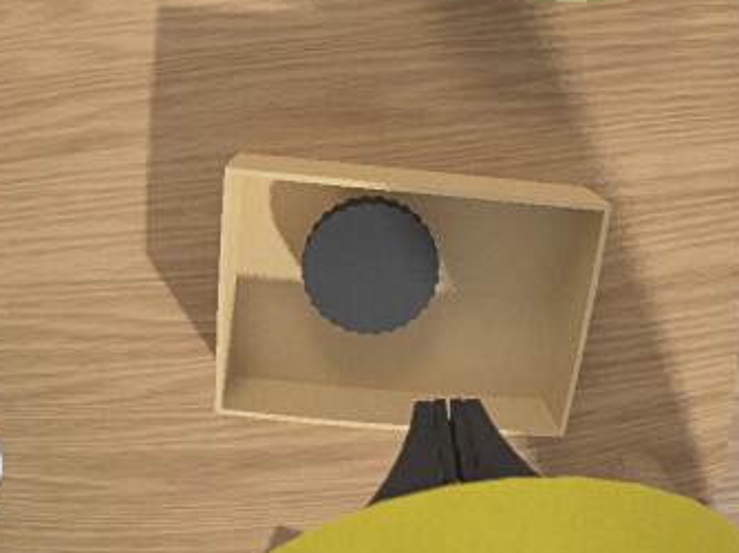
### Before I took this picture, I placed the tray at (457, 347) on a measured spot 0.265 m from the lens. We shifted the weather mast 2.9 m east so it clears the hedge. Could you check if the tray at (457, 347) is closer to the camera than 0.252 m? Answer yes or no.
No.

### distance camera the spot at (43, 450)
Depth: 0.282 m.

